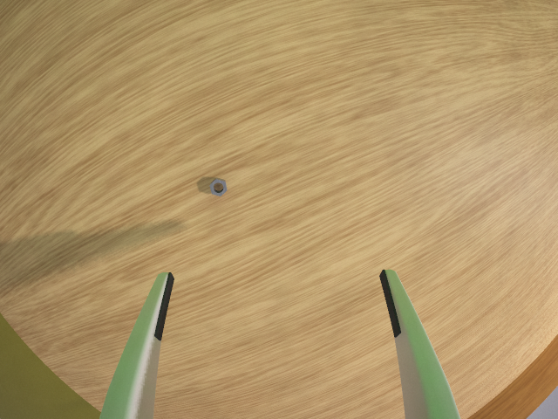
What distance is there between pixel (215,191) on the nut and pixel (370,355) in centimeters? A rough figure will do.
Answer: 23
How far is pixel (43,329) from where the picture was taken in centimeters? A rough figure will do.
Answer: 17
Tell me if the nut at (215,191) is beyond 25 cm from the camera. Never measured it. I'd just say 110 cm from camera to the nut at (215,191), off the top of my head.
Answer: No
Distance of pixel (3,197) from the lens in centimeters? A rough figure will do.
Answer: 13
